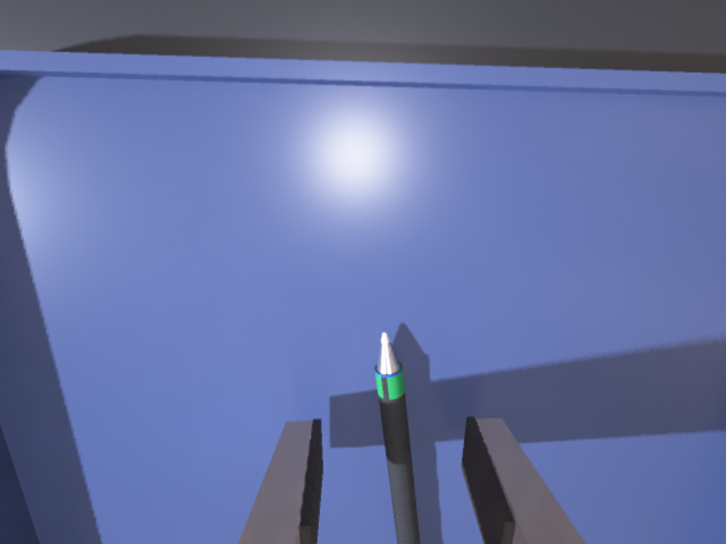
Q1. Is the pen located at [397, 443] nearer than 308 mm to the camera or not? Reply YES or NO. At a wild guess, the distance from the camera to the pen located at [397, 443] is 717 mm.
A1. YES.

